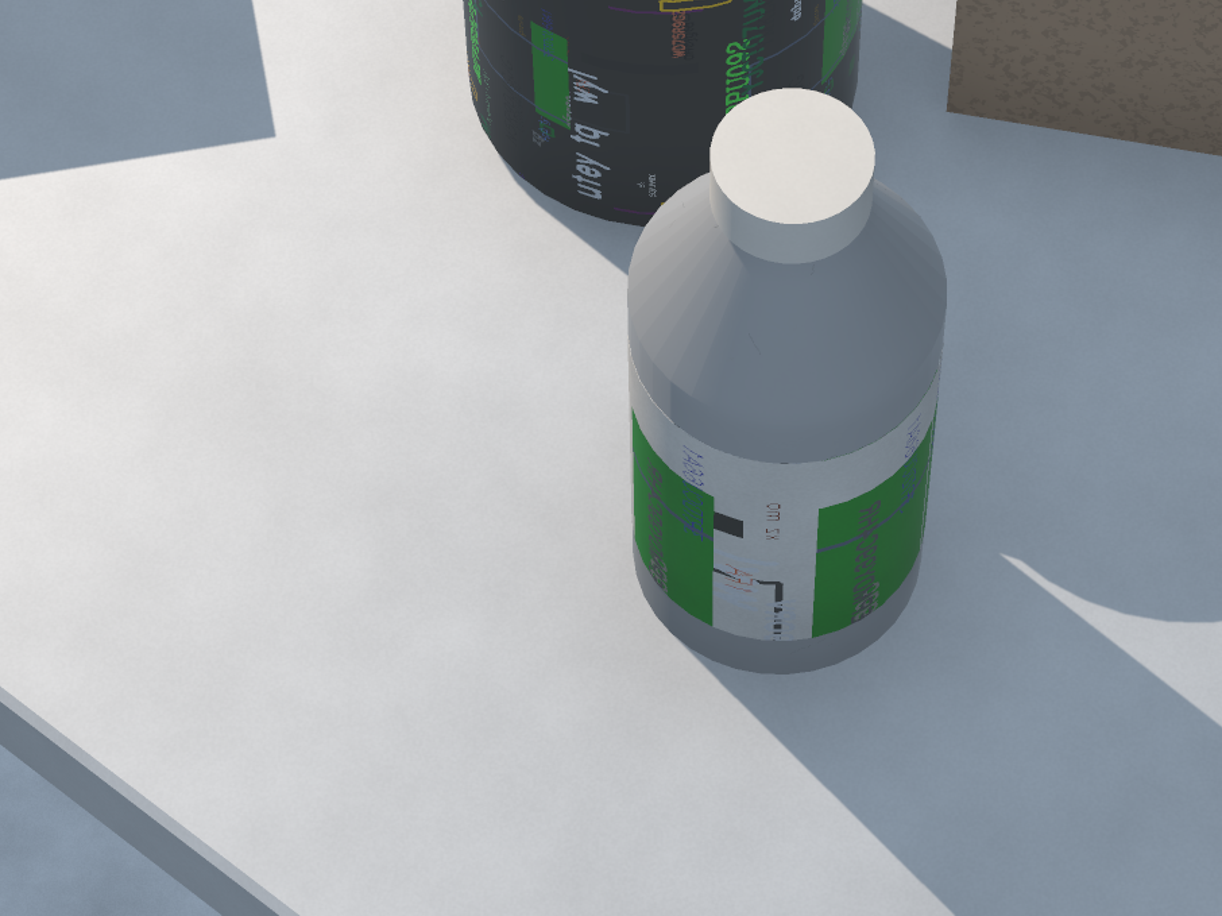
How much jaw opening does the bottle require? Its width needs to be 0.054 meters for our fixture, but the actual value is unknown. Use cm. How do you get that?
Depth ~ 78.8 cm
Edge pixels: (629, 381), (939, 381)
Size in pixels = 939 - 629 = 310 px
Focal length ~ 4110 px
True size = depth * size in pixels / focal length = 78.8 * 310 / 4110 = 5.9 cm
